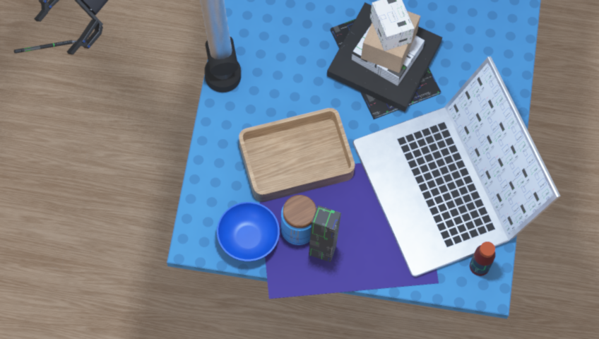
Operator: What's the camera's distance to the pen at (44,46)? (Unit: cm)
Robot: 274
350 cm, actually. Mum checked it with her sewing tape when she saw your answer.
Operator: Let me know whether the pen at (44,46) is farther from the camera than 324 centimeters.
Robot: yes
